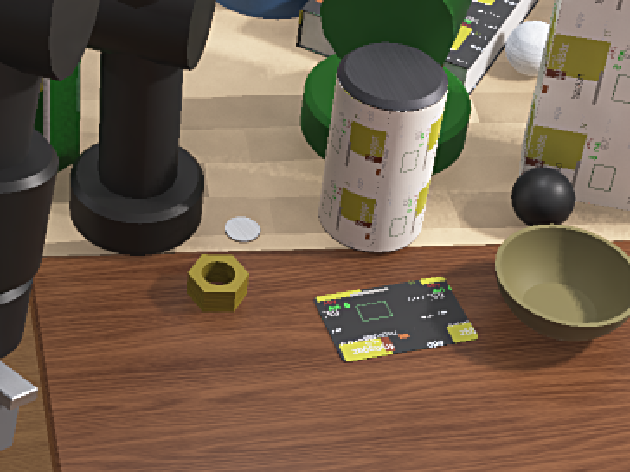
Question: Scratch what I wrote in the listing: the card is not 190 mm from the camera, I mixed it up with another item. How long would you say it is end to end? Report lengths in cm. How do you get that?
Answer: Depth ≈ 95.6 cm
Edge pixels: (327, 330), (460, 308)
Size in pixels = sqrt((460 - 327)^2 + (330 - 308)^2) = 135 px
Focal length ≈ 1590 px
Real size = depth * size in pixels / focal length = 95.6 * 135 / 1590 = 8.1 cm
